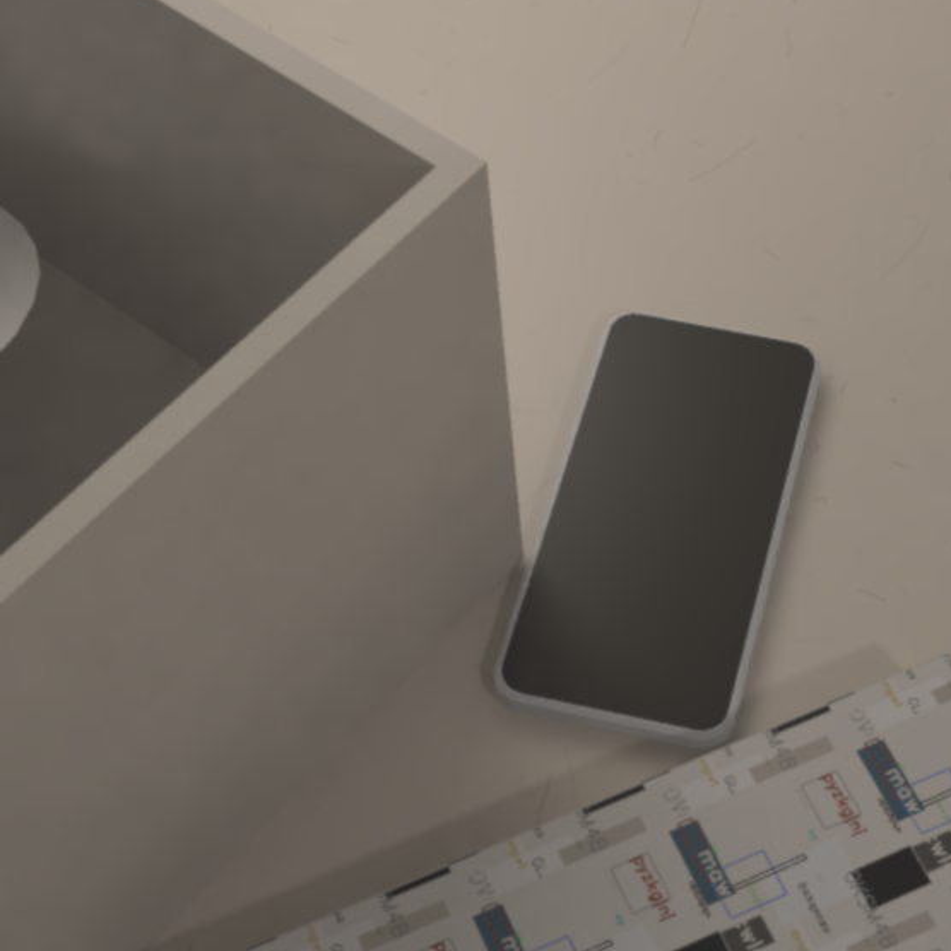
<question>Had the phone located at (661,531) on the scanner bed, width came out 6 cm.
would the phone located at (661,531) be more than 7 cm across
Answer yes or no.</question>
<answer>no</answer>
